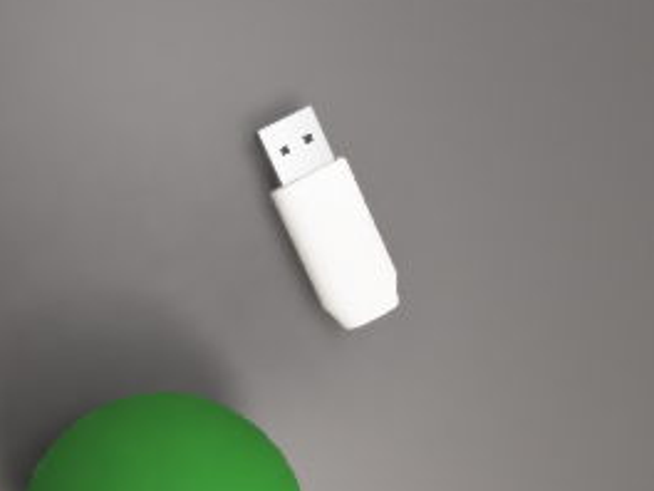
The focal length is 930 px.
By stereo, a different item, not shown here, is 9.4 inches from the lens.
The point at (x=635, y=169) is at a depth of 8.8 inches.
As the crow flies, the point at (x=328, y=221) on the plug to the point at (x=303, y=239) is 0.2 inches.
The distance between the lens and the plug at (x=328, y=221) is 7.5 inches.
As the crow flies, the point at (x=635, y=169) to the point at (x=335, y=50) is 2.8 inches.
